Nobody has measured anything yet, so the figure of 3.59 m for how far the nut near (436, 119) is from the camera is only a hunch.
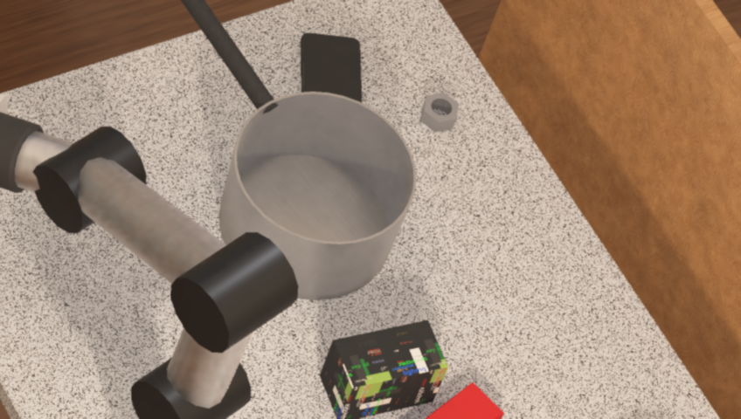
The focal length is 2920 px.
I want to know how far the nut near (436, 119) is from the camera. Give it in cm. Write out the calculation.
True size ≈ 4.0 cm
Endpoints: (422, 109), (456, 115)
Size in pixels = √((456 - 422)² + (115 - 109)²) = 35 px
Distance = focal length · true size / size in pixels = 2920 · 4.0 / 35 = 333.7 cm
